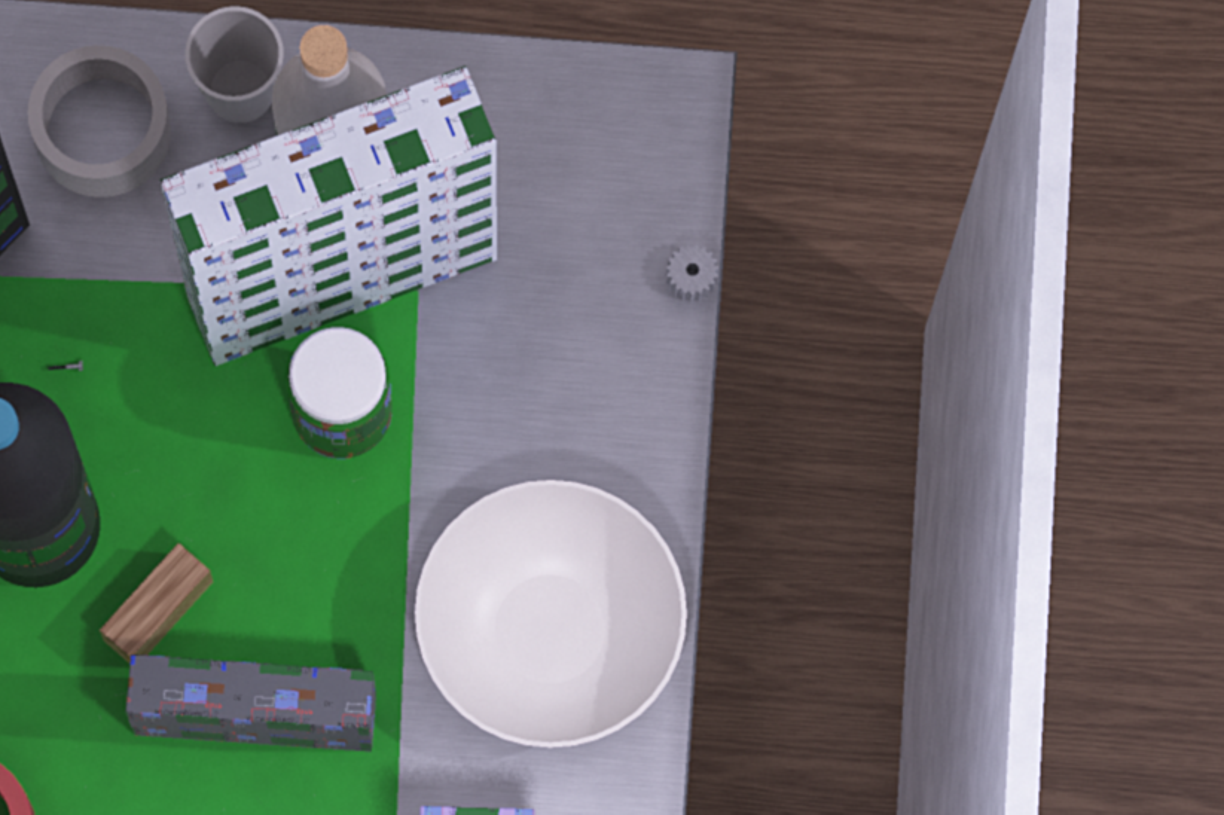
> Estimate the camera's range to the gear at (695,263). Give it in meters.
3.54
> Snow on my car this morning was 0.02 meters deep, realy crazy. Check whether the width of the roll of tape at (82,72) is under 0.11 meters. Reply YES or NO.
YES
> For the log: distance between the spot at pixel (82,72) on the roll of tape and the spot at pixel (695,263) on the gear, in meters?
0.45
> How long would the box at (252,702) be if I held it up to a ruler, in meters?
0.16
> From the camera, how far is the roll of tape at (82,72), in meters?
3.57
